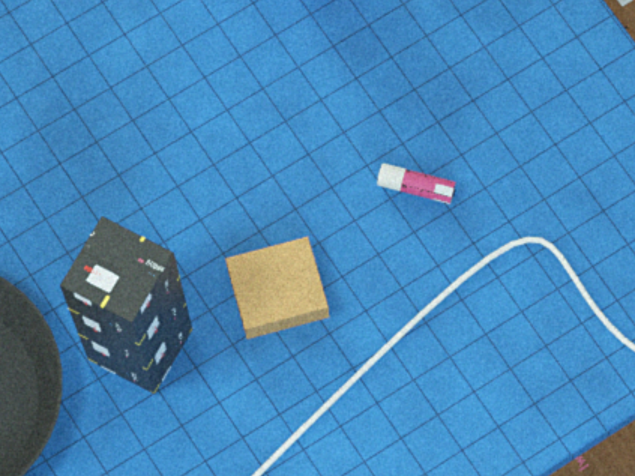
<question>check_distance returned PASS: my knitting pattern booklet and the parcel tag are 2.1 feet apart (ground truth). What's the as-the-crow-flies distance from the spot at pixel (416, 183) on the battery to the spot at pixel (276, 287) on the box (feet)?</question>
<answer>The 3D distance between the spot at pixel (416, 183) on the battery and the spot at pixel (276, 287) on the box comes to 0.5 feet.</answer>
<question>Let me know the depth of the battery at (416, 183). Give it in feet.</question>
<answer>Along the camera's viewing axis, the battery at (416, 183) is 8.1 feet out.</answer>
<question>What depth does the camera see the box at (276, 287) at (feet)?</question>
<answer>Relative to the camera, the box at (276, 287) sits at a depth of 7.9 feet.</answer>
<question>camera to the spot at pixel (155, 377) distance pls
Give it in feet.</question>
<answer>Along the camera's viewing axis, the spot at pixel (155, 377) is 7.8 feet out.</answer>
